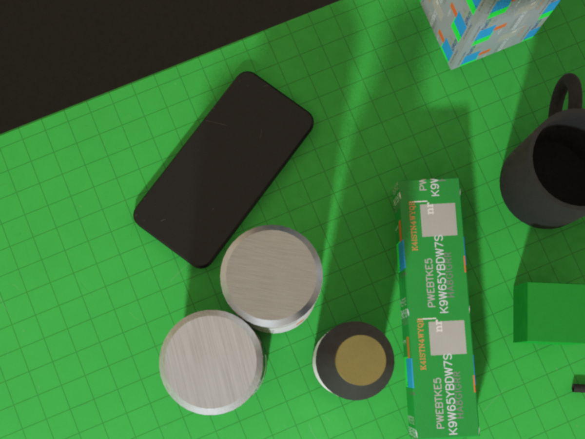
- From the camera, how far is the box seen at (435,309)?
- 67.2cm
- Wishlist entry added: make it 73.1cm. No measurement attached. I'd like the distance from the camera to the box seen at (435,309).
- 67.2cm
